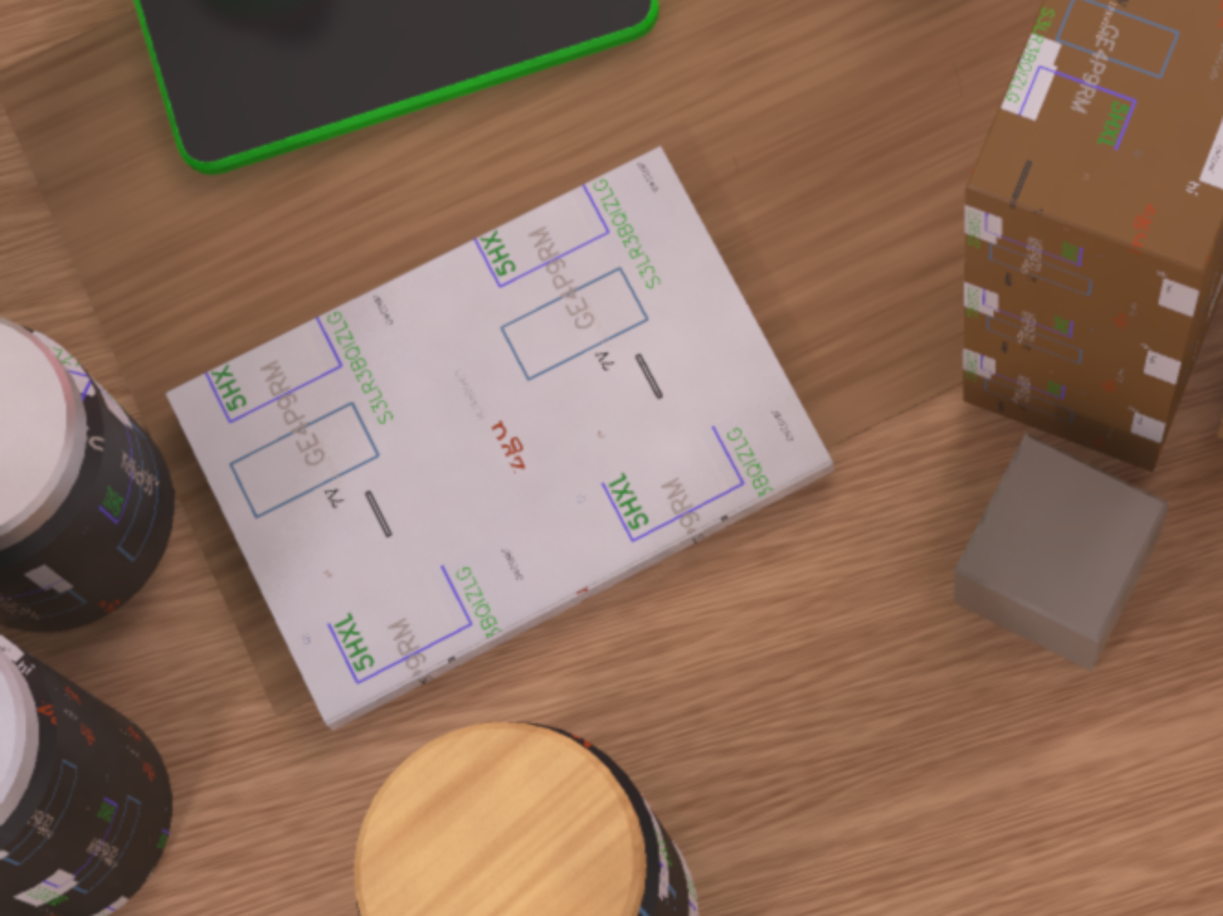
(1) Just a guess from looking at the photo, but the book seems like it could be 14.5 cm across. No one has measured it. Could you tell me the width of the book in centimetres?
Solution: I'd put it at 11.9 cm.
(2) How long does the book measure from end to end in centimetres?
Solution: around 17.2 cm
